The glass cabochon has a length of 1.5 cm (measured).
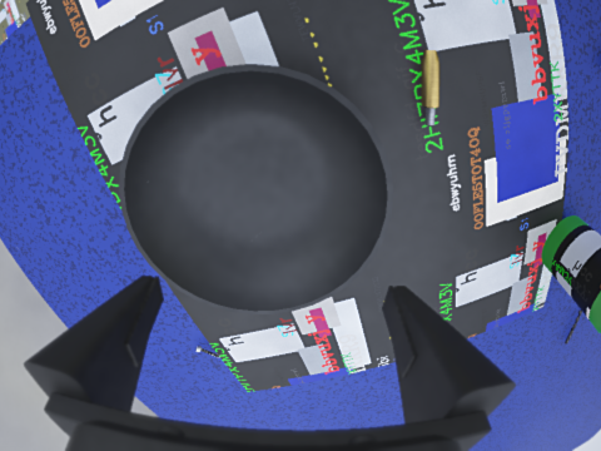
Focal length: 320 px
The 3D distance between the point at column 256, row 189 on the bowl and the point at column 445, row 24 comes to 14 cm.
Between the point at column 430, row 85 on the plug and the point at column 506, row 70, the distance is 5.9 cm.
